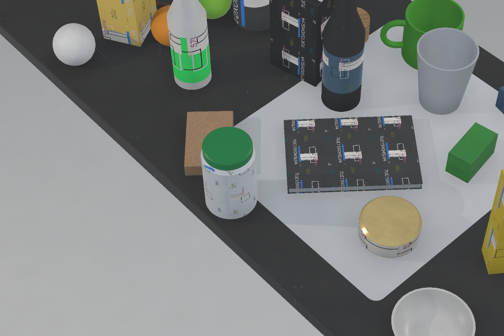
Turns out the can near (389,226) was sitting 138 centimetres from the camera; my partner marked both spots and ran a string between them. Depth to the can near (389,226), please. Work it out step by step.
Depth = 138.0 cm (your figure)
There's nothing to calculate: the depth is 138.0 cm.
